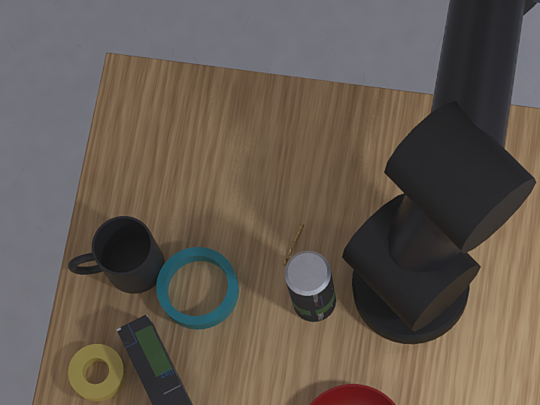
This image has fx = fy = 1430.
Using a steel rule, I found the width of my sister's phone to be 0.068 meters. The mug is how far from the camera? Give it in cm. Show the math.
Physical size: about 8.6 cm
Endpoints: (93, 241), (161, 267)
Apparent size = sqrt((161 - 93)^2 + (267 - 241)^2) = 73 px
Depth = focal length * physical size / apparent size = 1430 * 8.6 / 73 = 168.5 cm
